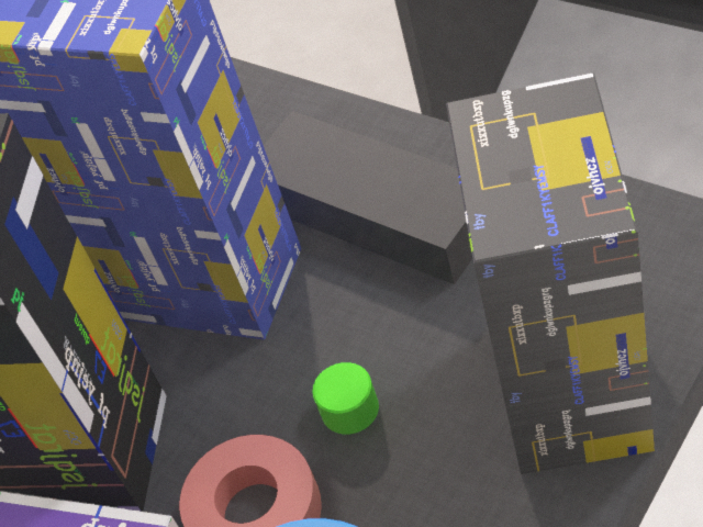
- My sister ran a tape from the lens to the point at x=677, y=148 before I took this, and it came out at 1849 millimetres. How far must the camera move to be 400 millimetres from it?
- 1449 millimetres.
